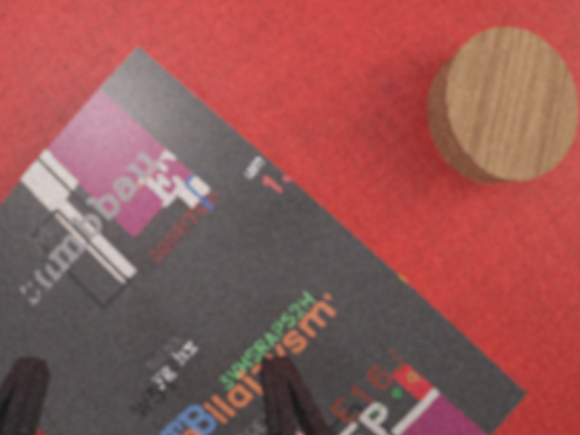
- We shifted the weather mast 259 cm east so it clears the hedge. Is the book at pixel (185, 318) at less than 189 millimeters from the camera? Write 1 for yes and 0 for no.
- 1
